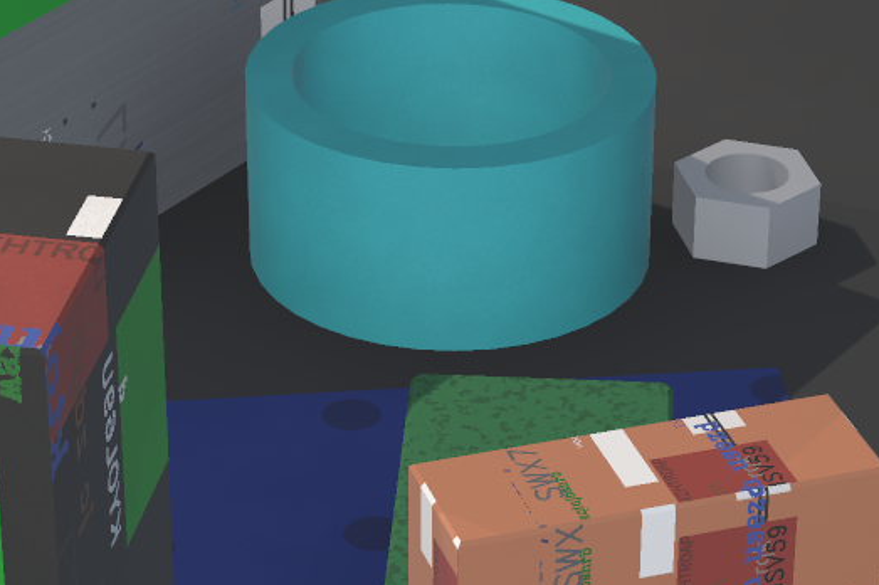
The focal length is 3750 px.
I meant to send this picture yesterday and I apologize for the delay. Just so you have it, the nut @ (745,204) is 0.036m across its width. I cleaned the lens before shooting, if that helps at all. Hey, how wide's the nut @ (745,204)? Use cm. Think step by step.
Real size ≈ 3.6 cm, as given
No estimate is needed, so the answer is 3.6 cm.
